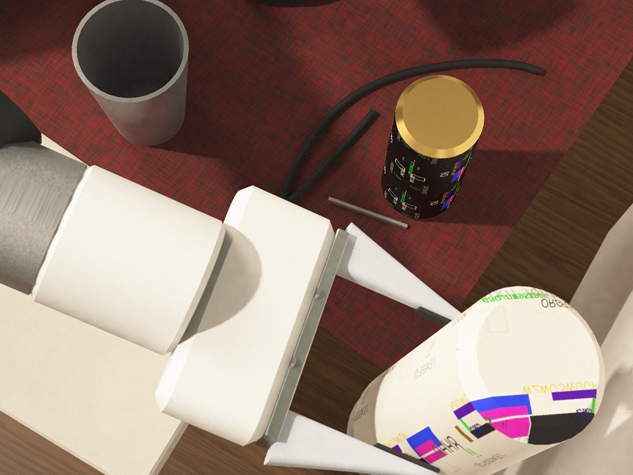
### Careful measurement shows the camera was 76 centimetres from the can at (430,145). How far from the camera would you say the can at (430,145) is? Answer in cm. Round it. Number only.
76

